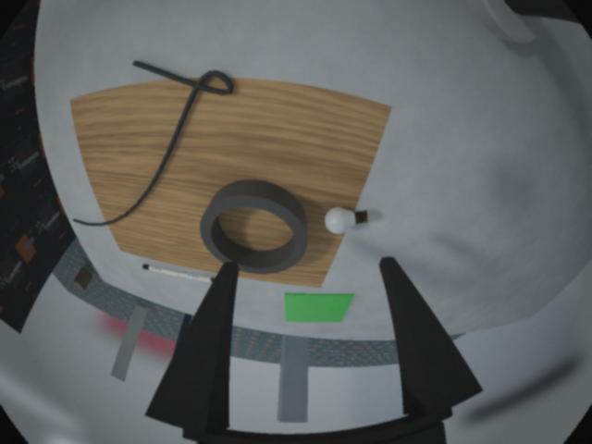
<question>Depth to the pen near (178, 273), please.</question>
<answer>~261 mm</answer>
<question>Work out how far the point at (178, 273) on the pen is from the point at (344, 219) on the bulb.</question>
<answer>~231 mm</answer>
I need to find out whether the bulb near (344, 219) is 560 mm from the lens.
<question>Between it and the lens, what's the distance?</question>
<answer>~172 mm</answer>
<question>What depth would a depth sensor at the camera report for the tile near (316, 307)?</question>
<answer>~307 mm</answer>
